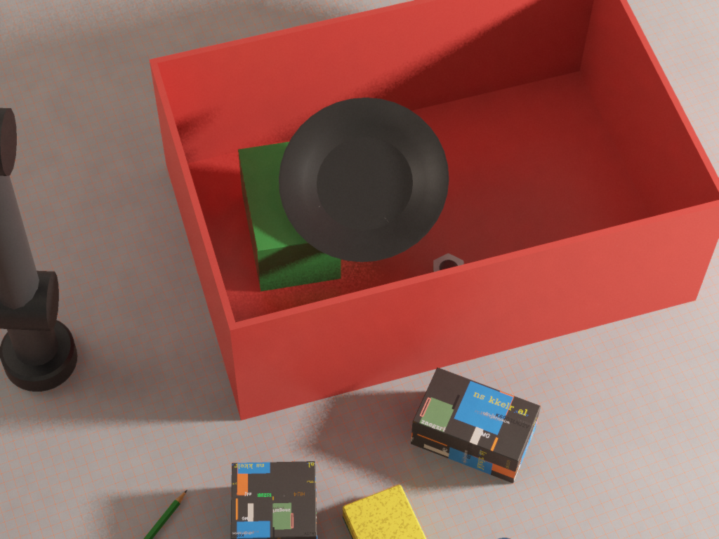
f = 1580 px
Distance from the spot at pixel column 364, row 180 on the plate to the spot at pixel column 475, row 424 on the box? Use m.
It's about 0.34 meters.

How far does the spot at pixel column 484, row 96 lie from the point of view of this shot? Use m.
About 2.19 meters.

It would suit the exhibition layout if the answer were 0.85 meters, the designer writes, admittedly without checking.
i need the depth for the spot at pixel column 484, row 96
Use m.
I'd estimate 2.19 meters.

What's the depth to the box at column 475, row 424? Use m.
The box at column 475, row 424 sits about 1.85 meters away.

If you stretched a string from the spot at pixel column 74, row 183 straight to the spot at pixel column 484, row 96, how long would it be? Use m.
roughly 0.57 meters

